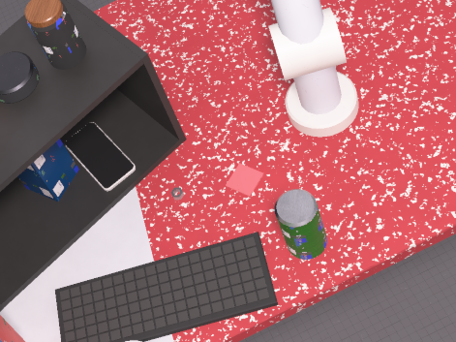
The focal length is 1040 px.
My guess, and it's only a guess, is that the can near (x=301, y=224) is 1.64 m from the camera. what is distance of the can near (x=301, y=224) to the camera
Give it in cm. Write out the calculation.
Physical size ≈ 6.4 cm
Endpoints: (281, 230), (321, 217)
Size in the image = √((321 - 281)² + (230 - 217)²) = 42 px
Depth = focal length · physical size / size in the image = 1040 · 6.4 / 42 = 158.5 cm
